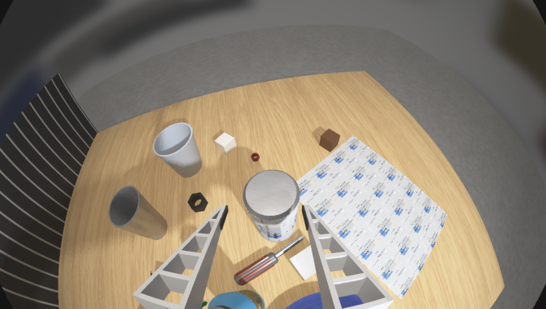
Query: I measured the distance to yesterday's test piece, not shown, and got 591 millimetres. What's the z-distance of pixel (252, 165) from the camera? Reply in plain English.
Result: Pixel (252, 165) sits about 384 millimetres away.
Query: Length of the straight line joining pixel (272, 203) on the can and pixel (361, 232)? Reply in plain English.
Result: 190 millimetres
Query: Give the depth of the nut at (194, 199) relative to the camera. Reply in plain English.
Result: About 332 millimetres from the camera.
